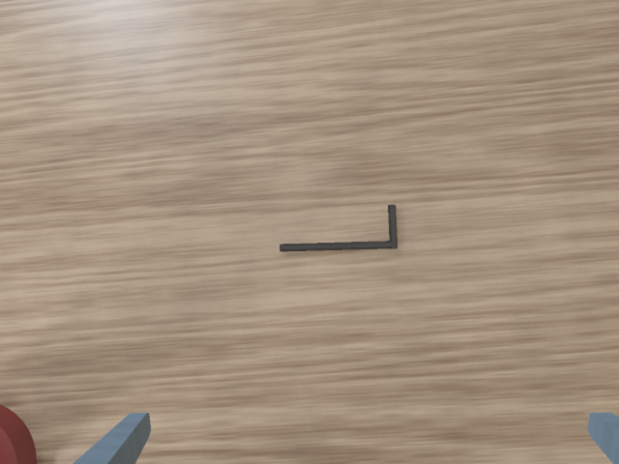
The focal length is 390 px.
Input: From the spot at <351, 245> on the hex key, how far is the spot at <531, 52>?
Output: 7.8 inches
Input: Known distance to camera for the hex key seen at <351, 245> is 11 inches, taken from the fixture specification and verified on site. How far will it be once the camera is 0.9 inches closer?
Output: 10.1 inches
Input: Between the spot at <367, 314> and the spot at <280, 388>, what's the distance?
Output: 3.2 inches
